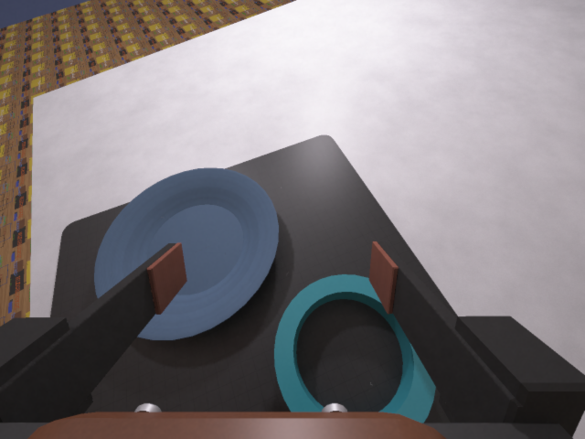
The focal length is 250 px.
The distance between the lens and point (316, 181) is 26.2cm.
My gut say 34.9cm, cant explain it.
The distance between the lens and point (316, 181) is 26.2cm.
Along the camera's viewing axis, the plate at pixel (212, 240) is 23.4cm out.
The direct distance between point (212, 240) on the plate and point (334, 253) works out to 11.4cm.
